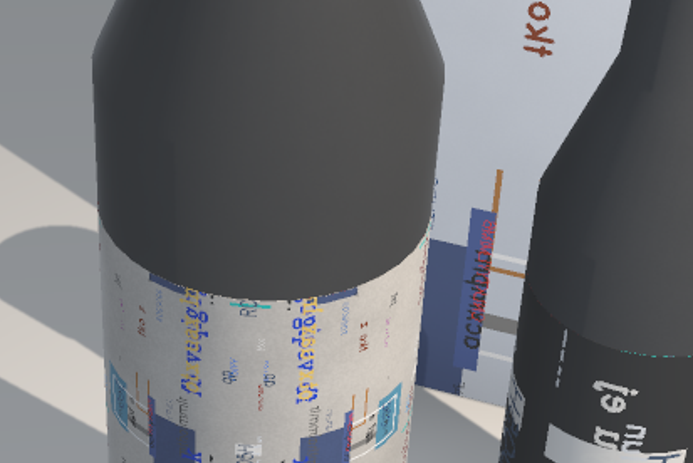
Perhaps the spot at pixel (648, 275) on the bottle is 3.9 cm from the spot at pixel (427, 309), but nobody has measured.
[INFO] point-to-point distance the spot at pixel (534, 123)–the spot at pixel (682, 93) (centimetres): 11.8
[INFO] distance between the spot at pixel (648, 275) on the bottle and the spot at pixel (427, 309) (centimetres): 16.1
